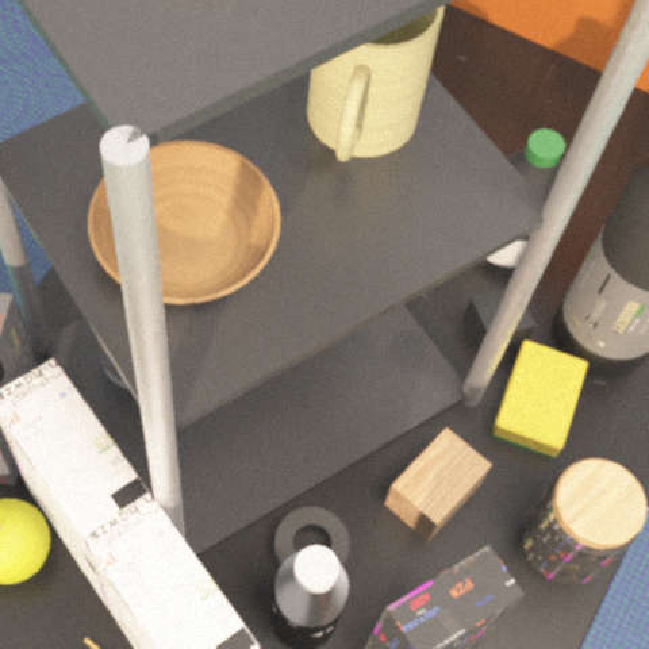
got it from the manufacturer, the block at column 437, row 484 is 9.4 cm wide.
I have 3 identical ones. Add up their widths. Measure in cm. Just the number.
28.2
